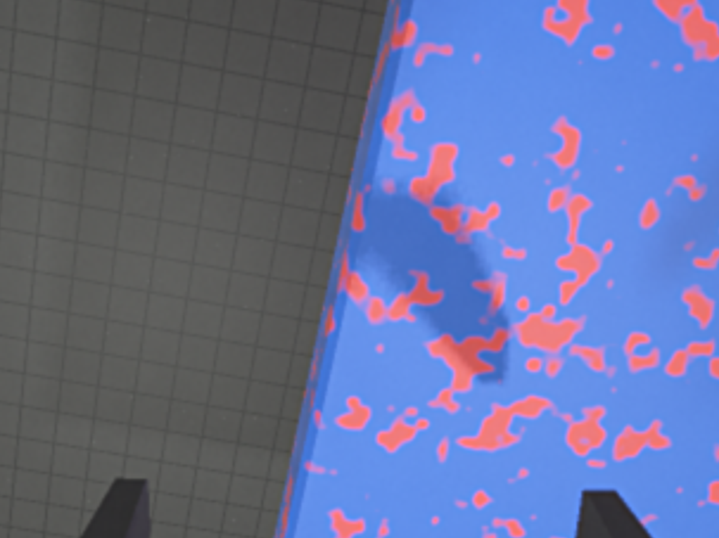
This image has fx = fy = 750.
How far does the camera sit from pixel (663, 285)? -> The depth of pixel (663, 285) is 15.7 cm.
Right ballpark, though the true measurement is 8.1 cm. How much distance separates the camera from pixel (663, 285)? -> The depth of pixel (663, 285) is 8.1 cm.
